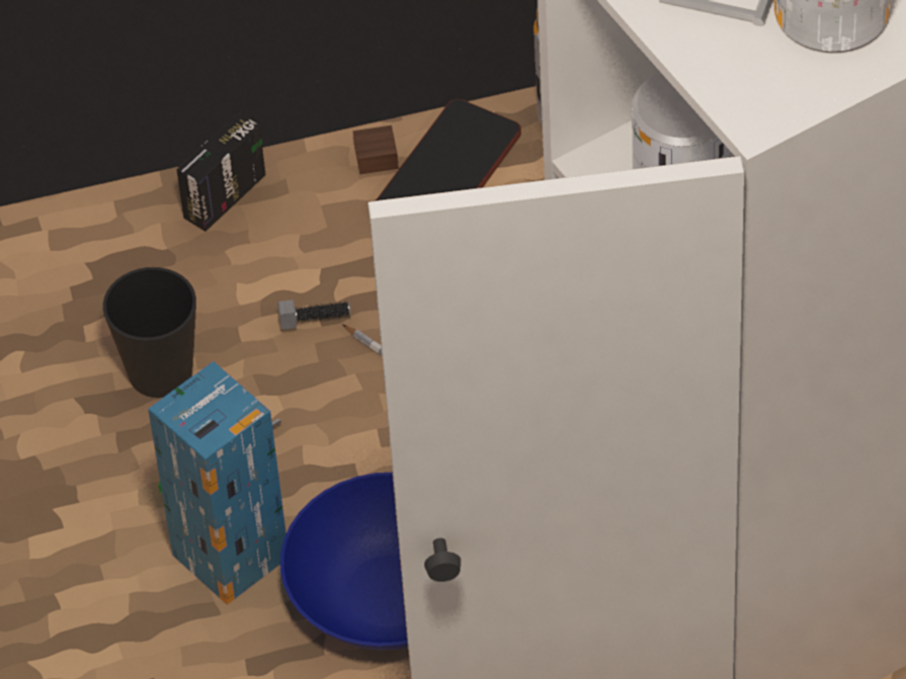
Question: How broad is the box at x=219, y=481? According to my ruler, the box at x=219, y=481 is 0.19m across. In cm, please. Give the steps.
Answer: True size ≈ 19.0 cm (as stated)
Answer: 19.0 cm
